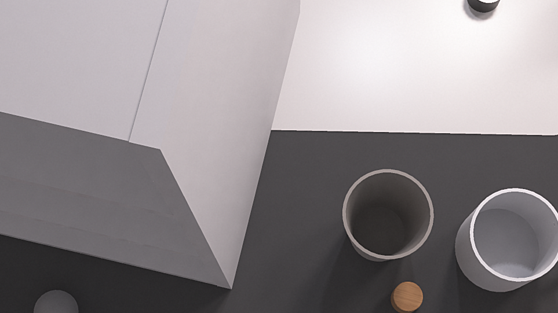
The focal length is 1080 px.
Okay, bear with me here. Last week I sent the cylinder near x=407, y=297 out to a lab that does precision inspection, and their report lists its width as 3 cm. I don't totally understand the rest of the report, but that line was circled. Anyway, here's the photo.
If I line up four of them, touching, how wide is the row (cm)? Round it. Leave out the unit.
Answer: 12
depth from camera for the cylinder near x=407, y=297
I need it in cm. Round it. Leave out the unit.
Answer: 101
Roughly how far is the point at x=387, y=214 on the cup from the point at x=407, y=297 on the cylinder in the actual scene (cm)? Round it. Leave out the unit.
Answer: 9
